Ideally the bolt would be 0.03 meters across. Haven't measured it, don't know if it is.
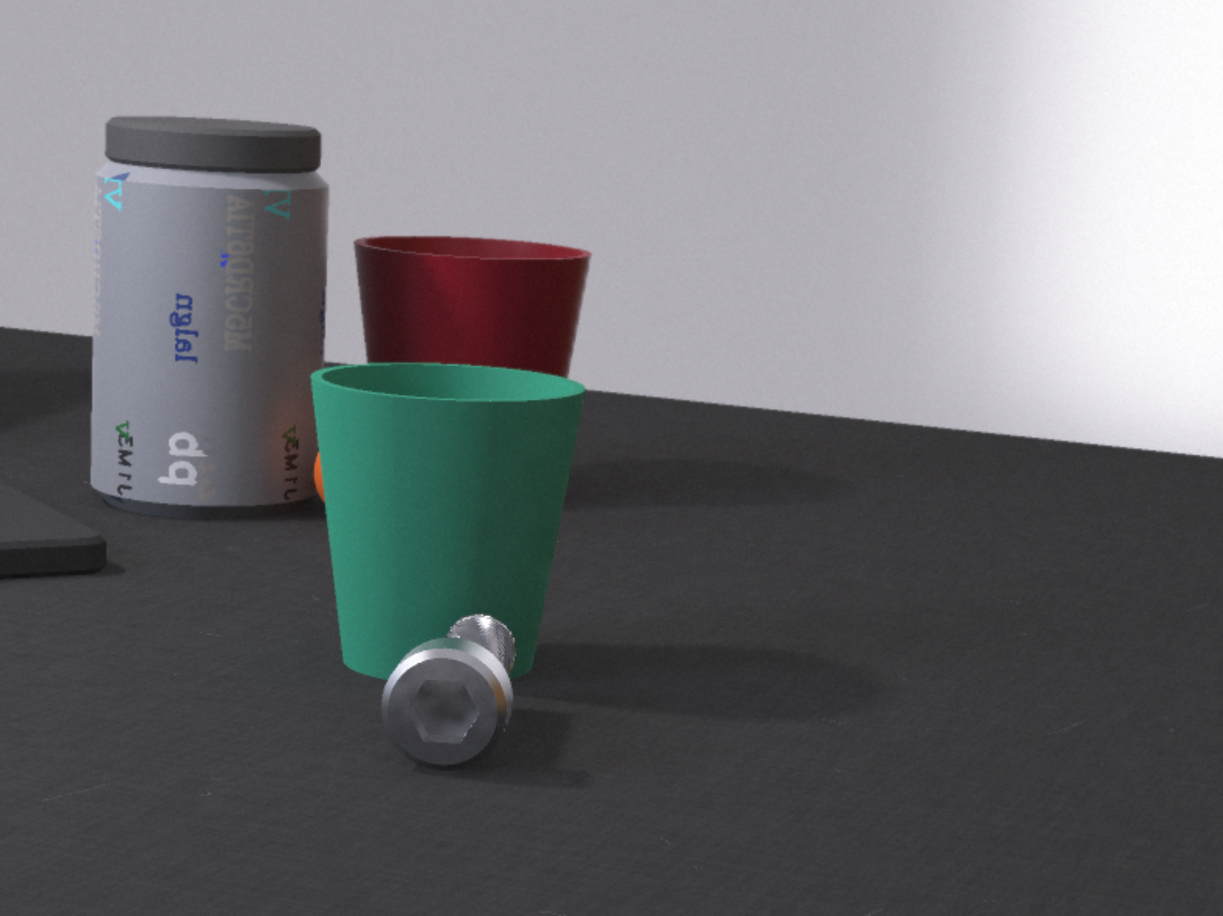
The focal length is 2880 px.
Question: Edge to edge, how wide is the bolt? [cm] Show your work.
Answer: Distance from the camera ≈ 70.4 cm
Edges: (386, 688), (512, 695)
Size in the image = √((512 − 386)² + (695 − 688)²) = 126 px
Physical size = distance from the camera × size in the image / focal length = 70.4 × 126 / 2880 = 3.1 cm
